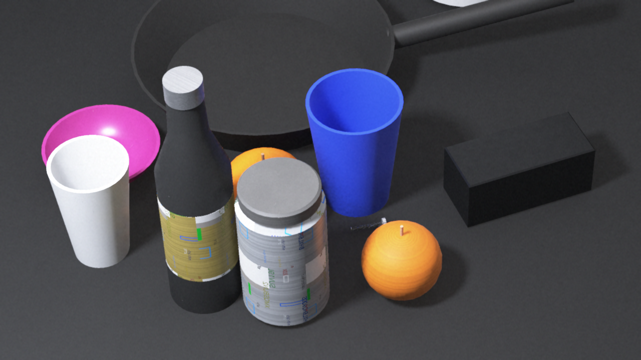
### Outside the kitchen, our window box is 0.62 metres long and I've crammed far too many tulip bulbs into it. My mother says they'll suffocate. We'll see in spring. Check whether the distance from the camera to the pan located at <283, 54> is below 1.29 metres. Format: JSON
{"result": false}

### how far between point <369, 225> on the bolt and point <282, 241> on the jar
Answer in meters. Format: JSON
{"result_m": 0.16}

